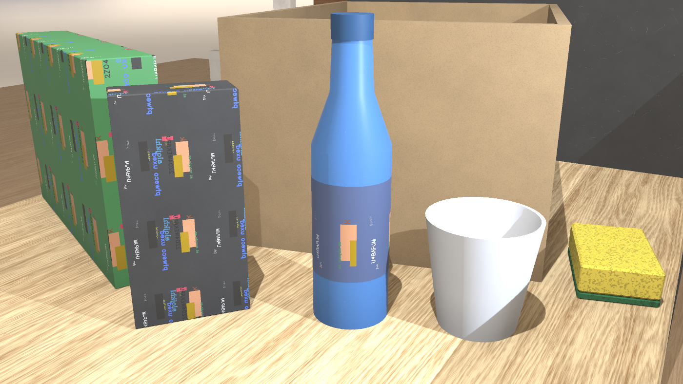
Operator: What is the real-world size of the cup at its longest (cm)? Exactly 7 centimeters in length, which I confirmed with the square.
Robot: 7 cm
